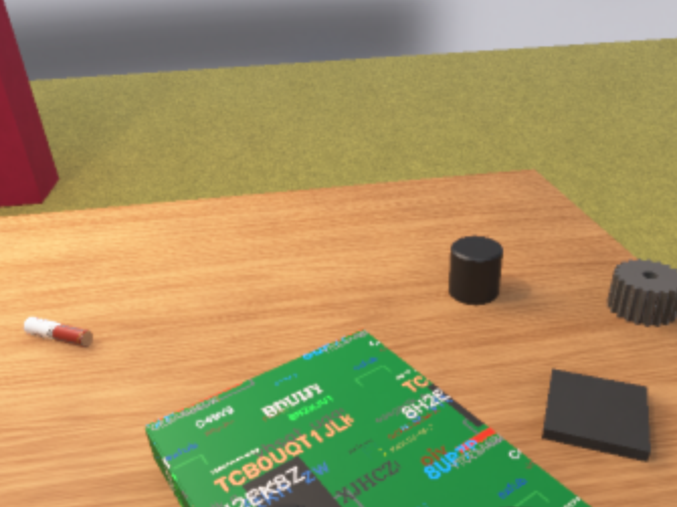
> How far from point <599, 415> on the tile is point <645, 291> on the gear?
About 98 millimetres apart.
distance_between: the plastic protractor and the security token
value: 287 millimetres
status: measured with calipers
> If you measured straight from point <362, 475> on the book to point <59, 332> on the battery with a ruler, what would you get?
About 218 millimetres, straight-line.
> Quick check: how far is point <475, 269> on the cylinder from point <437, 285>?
My estimate is 43 millimetres.
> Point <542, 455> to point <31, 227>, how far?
roughly 444 millimetres
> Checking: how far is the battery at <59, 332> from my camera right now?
That's 362 millimetres.
